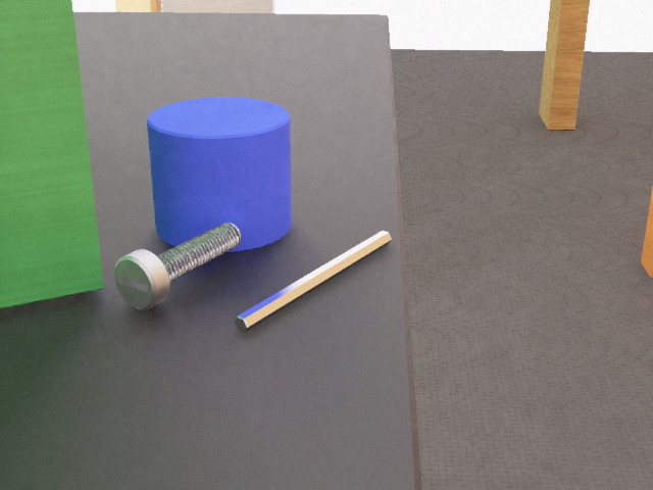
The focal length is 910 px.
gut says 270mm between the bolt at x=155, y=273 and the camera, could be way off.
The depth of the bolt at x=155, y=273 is 289mm.
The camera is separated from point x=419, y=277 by 2196mm.
